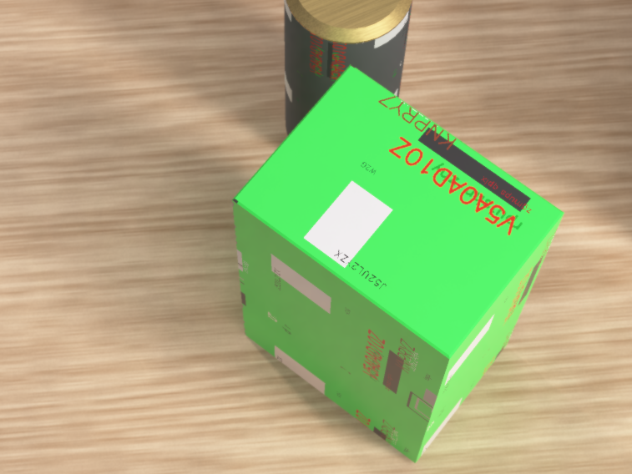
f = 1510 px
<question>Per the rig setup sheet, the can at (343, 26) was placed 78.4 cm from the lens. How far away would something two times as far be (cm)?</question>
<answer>156.8</answer>
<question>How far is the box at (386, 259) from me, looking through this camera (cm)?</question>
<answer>70.1</answer>
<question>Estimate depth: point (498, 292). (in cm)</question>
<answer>69.6</answer>
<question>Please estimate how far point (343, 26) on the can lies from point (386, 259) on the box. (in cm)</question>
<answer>14.7</answer>
